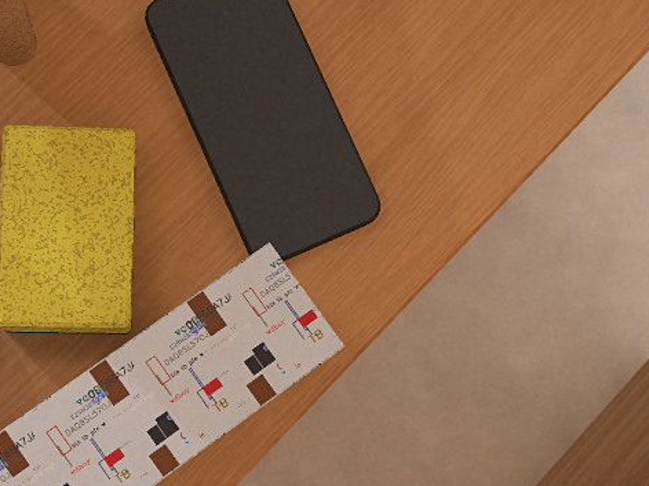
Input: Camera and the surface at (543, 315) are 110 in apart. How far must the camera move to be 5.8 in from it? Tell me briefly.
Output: That would be 104.2 in.
